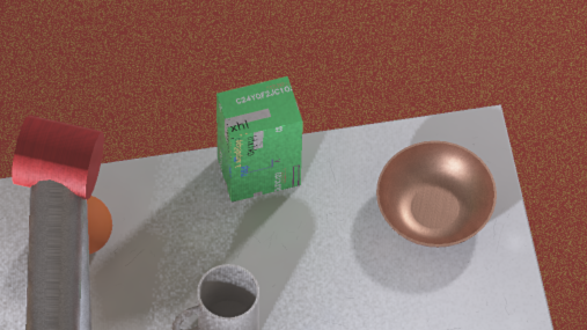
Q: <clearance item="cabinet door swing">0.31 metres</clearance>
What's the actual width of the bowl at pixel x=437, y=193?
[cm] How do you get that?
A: Distance from the camera ~ 425.8 cm
Opposite edges: (396, 153), (476, 233)
Size in the image = sqrt((476 - 396)**2 + (233 - 153)**2) = 113 px
Focal length ~ 3360 px
Real size = distance from the camera * size in the image / focal length = 425.8 * 113 / 3360 = 14.3 cm
